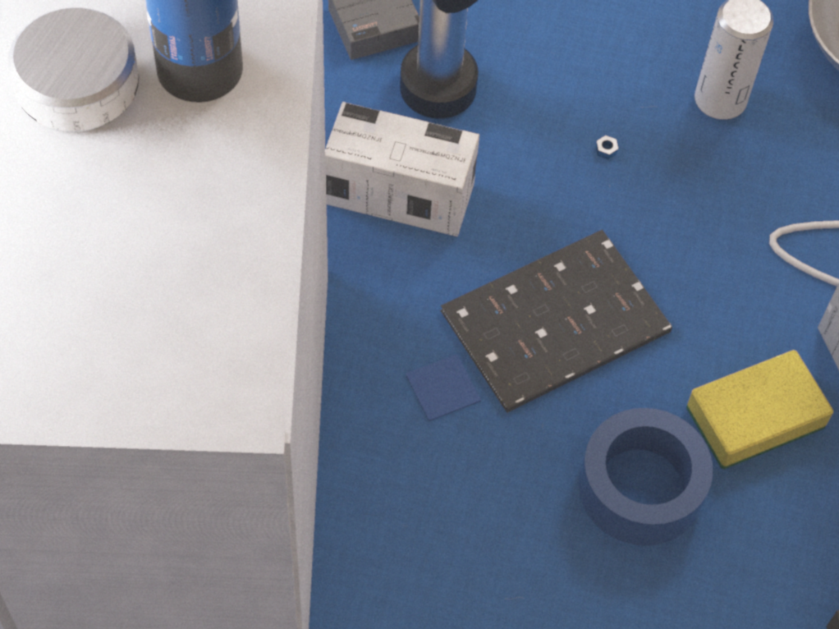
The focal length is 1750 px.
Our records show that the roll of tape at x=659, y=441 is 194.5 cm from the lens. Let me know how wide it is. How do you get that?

Distance = 194.5 cm, as given
Edges: (585, 451), (703, 501)
Size in pixels = √((703 − 585)² + (501 − 451)²) = 128 px
Physical size = distance × size in pixels / focal length = 194.5 × 128 / 1750 = 14.2 cm
